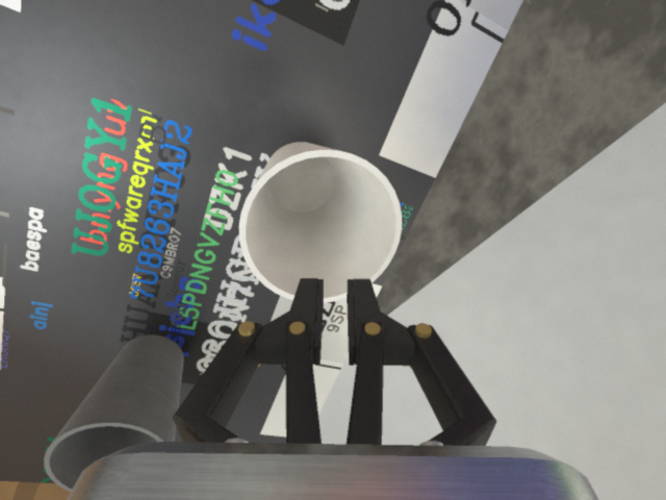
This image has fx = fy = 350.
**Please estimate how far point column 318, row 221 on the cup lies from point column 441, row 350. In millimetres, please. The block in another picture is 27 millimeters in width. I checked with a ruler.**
About 182 millimeters.

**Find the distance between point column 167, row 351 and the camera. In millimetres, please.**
About 300 millimeters.

